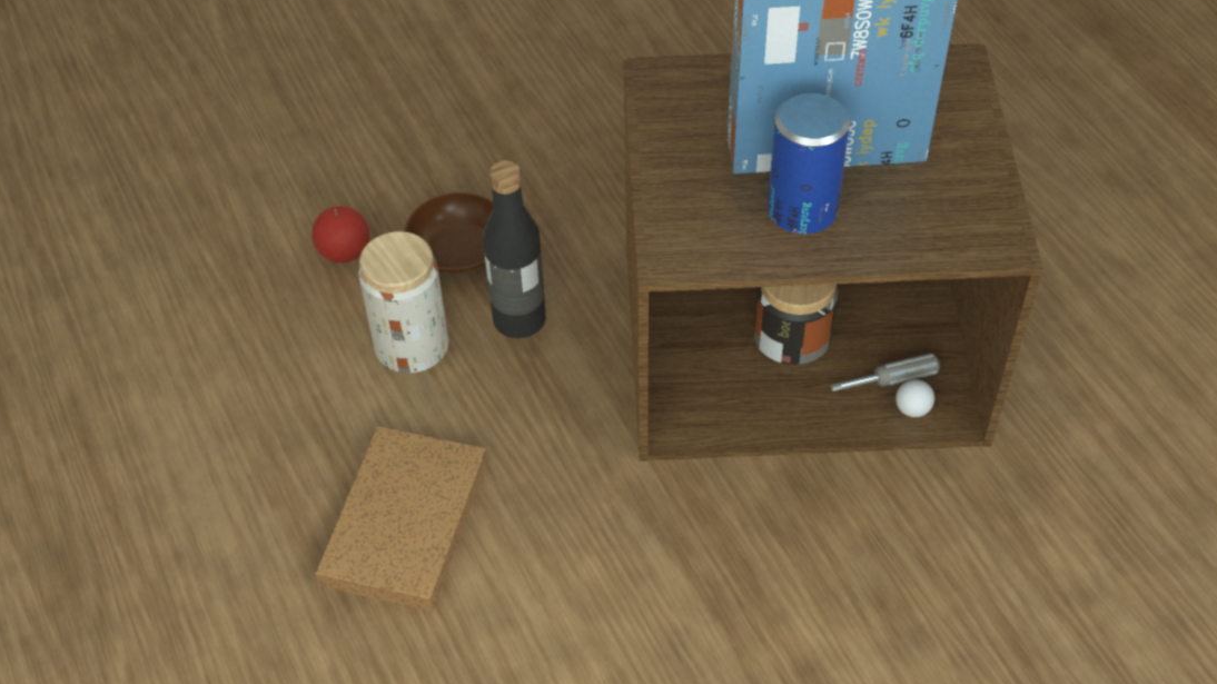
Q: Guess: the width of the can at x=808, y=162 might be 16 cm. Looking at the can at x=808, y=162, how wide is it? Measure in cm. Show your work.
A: Depth ≈ 146.0 cm
Endpoints: (771, 160), (843, 166)
Size in the image = √((843 - 771)² + (166 - 160)²) = 72 px
Focal length ≈ 1640 px
Physical size = depth × size in the image / focal length = 146.0 × 72 / 1640 = 6.4 cm
